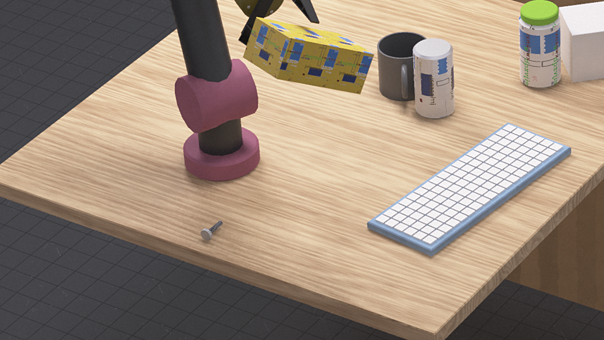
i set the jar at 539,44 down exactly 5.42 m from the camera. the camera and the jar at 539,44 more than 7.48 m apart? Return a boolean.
false
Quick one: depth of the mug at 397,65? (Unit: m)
5.43 m from the camera.
